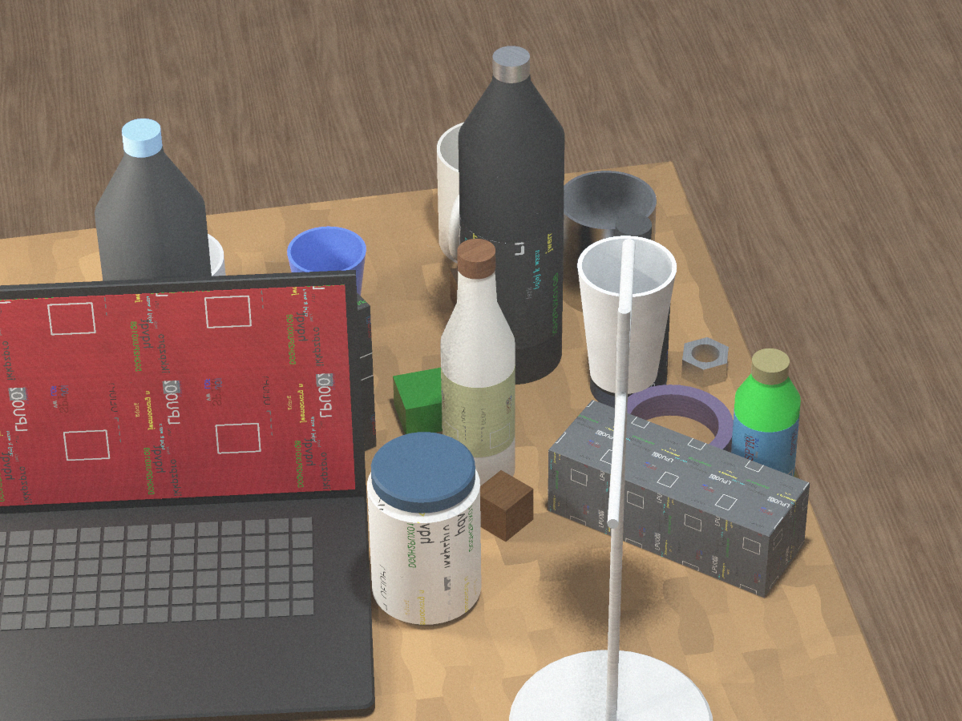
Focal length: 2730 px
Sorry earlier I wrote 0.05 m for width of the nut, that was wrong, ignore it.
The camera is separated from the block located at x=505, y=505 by 2.2 m.
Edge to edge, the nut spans 0.04 m.
